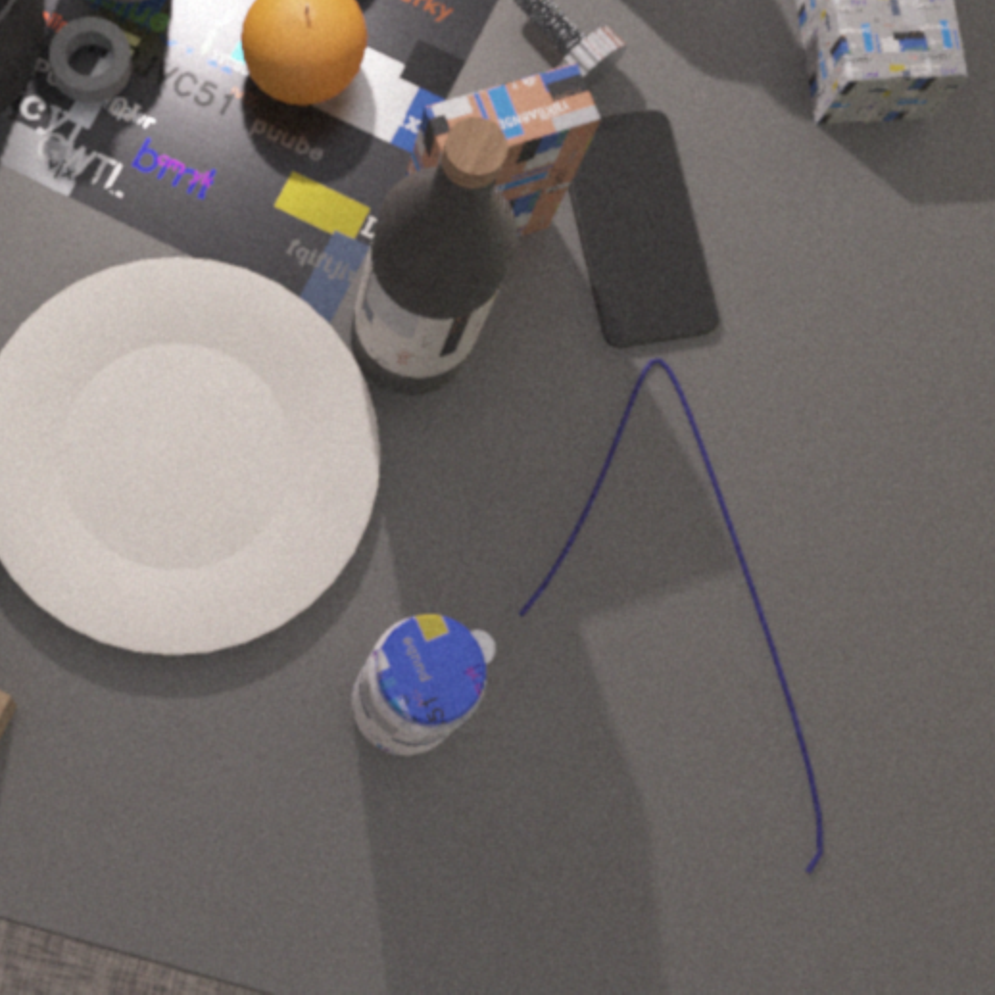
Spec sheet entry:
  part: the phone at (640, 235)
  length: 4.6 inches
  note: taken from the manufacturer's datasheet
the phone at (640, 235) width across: 2.2 inches.
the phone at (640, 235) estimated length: 4.6 inches.
